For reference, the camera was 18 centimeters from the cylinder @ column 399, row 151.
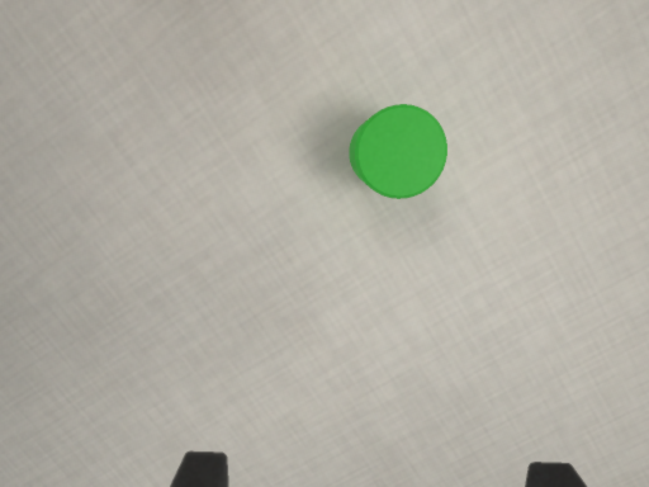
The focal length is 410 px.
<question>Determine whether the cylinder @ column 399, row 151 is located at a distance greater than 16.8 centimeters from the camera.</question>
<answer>yep</answer>
